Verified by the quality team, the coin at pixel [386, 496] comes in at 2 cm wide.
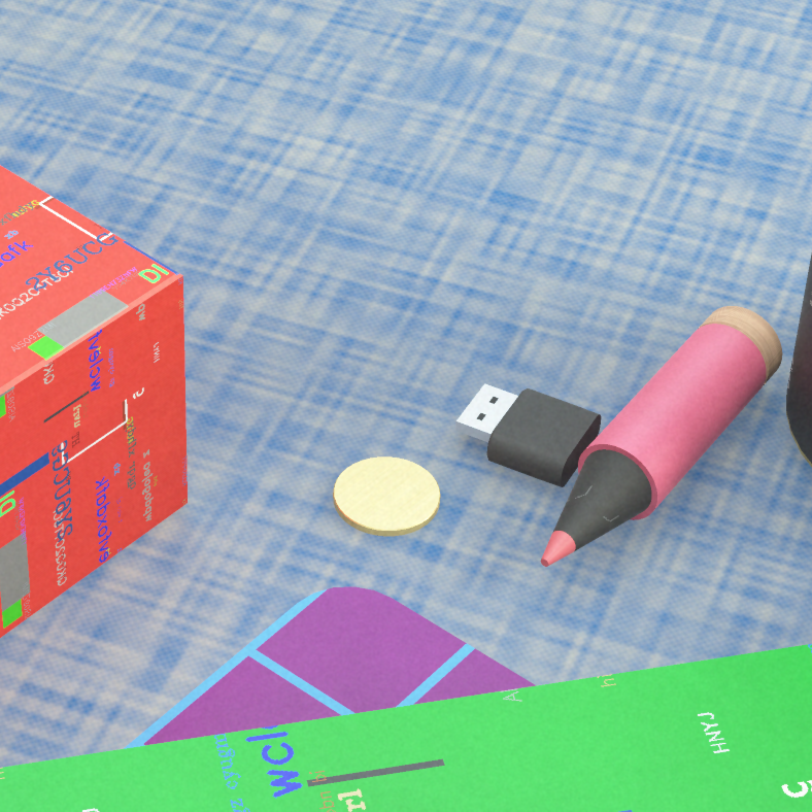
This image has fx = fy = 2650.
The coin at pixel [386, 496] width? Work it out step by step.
Actual size = 2.0 cm (given)
So the width is 2.0 cm.
